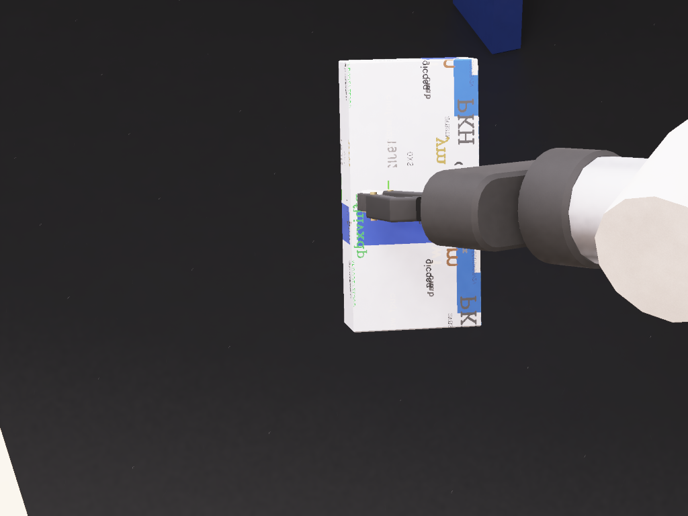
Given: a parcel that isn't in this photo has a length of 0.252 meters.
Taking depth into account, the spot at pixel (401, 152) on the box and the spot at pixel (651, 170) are 0.225 meters apart.
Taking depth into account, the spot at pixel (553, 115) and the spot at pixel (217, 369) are 0.794 meters apart.
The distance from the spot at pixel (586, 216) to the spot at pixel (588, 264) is 0.041 meters.
